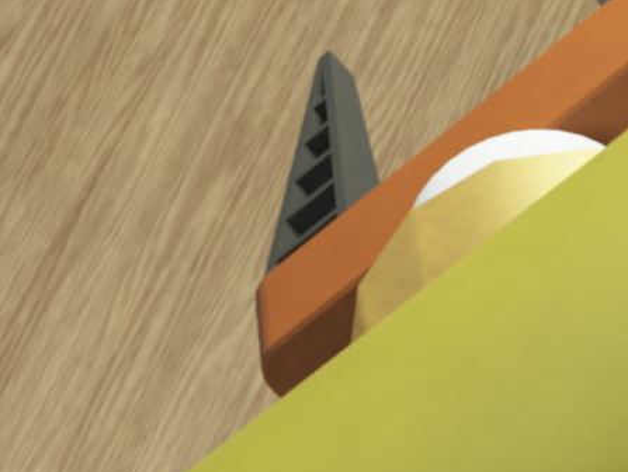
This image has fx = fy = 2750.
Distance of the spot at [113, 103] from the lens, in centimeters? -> 216 centimetres
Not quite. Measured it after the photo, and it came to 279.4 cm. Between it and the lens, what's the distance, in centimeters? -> 279.4 centimetres
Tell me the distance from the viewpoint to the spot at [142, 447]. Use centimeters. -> 259.2 centimetres
